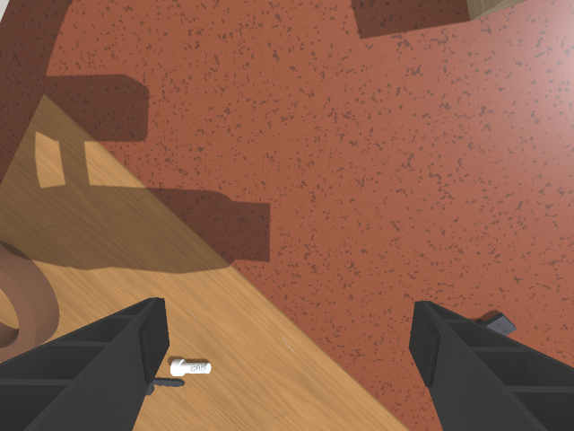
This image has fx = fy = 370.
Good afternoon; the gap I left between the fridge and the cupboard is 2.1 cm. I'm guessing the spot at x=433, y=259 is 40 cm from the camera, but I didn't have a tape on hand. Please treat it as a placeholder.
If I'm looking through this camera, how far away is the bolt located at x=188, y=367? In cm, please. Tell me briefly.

Maybe 28.8 centimeters.

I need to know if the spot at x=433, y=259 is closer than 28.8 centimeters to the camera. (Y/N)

Y

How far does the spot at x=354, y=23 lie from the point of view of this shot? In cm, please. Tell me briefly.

Estimated at 18.8 centimeters.

